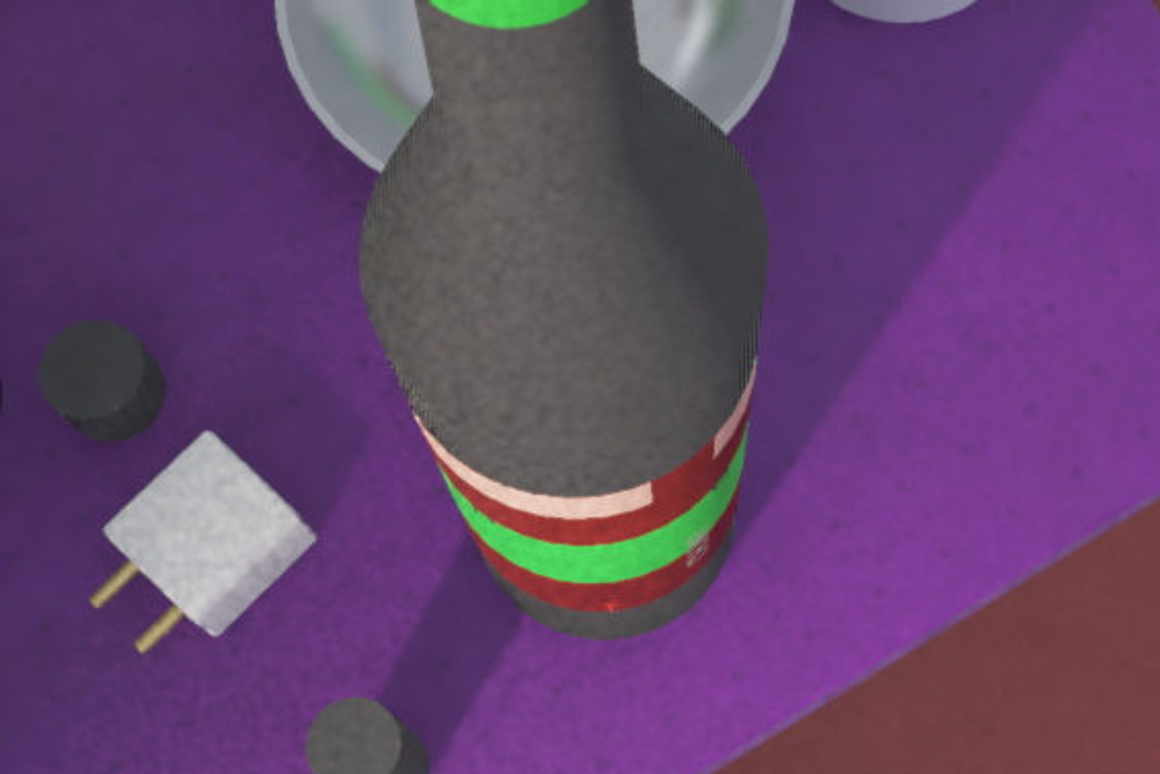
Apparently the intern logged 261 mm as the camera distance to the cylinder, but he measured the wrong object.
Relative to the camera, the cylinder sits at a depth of 413 mm.
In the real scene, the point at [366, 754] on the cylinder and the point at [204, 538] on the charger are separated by 85 mm, point to point.
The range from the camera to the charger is 453 mm.
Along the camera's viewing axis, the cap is 472 mm out.
